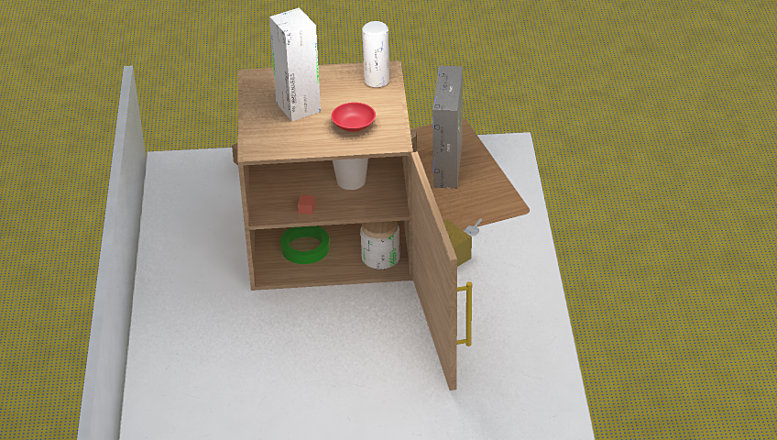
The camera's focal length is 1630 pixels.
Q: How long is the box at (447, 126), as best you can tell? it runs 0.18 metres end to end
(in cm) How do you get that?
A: Physical size ≈ 18.0 cm (as stated)
No estimate is needed, so the answer is 18.0 cm.
